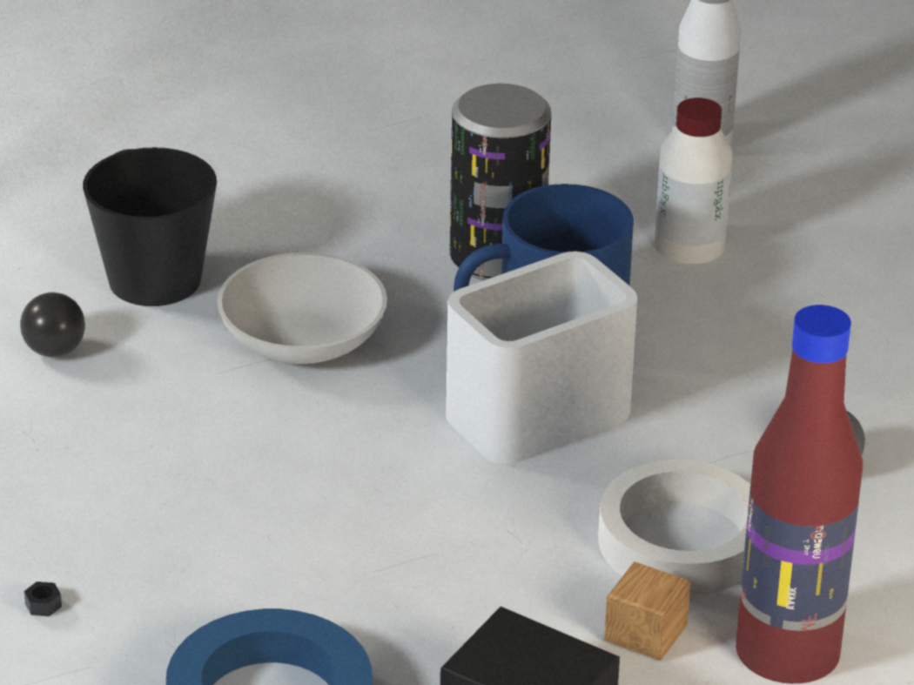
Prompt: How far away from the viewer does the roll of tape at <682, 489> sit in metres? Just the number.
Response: 1.82

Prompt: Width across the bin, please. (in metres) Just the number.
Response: 0.12

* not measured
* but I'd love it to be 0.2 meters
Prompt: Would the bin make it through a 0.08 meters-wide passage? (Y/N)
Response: N

